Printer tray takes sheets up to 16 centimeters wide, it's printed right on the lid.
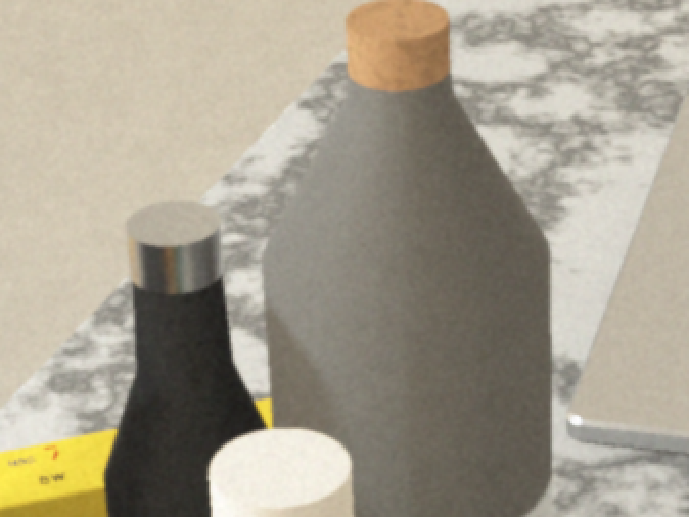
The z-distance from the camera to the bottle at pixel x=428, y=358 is 76 centimeters.
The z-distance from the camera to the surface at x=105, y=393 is 117 centimeters.
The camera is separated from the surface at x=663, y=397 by 113 centimeters.
